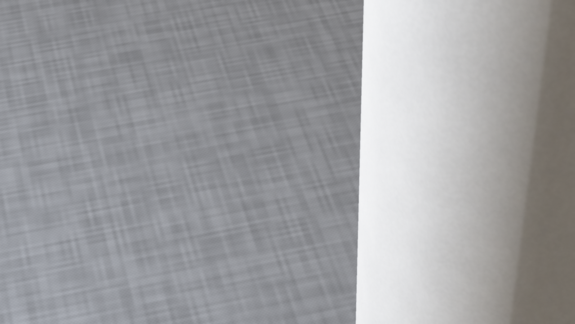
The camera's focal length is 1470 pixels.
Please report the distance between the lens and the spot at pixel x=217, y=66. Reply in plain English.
Close to 118.3 centimetres.
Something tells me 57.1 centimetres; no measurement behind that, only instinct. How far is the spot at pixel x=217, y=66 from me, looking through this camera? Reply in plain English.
Roughly 118.3 centimetres.
